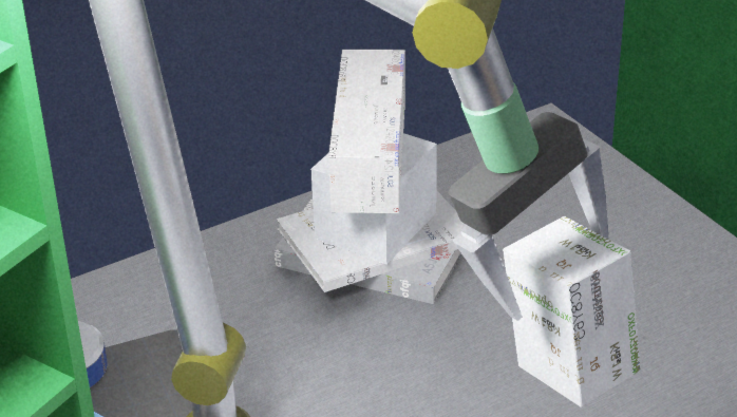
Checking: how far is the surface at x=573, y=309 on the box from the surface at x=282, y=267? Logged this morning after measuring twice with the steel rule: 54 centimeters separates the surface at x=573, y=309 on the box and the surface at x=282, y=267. I get 54 centimeters.
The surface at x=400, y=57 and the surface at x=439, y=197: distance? It comes to 16.9 centimeters.
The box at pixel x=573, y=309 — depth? The camera is 114.4 centimeters from the box at pixel x=573, y=309.
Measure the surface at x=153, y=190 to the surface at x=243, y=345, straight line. 20.4 centimeters
